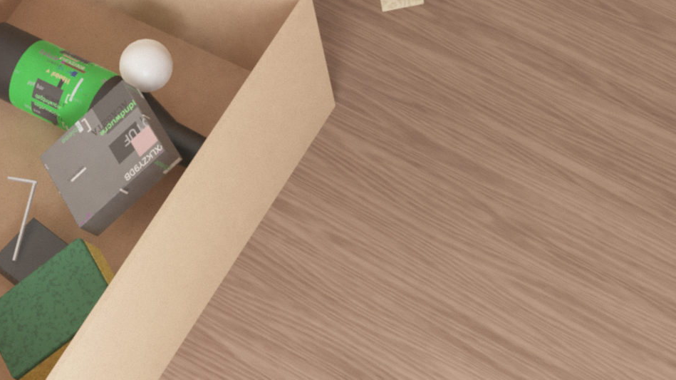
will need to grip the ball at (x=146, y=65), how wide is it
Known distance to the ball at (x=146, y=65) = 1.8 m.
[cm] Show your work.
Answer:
Distance from the camera = 180.0 cm (from the question)
Edges: (124, 50), (169, 79)
Size in pixels = √((169 − 124)² + (79 − 50)²) = 54 px
Focal length ≈ 2270 px
Physical size = distance from the camera × size in pixels ÷ focal length = 180.0 × 54 ÷ 2270 = 4.3 cm
